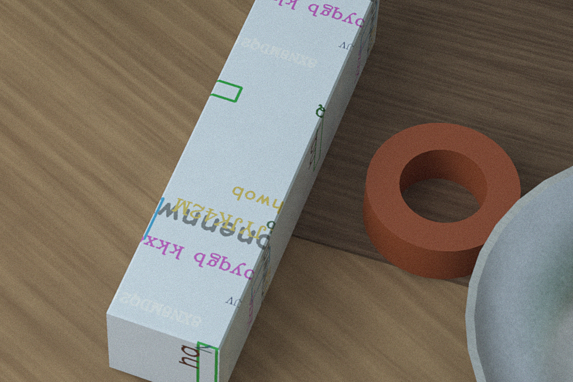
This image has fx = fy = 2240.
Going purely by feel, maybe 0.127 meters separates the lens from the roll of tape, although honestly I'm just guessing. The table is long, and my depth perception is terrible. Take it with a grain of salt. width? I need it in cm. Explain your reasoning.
Distance from the camera ~ 80.8 cm
Opposite edges: (373, 157), (490, 232)
Apparent span = sqrt((490 - 373)**2 + (232 - 157)**2) = 139 px
Real span = distance from the camera * apparent span / focal length = 80.8 * 139 / 2240 = 5.0 cm
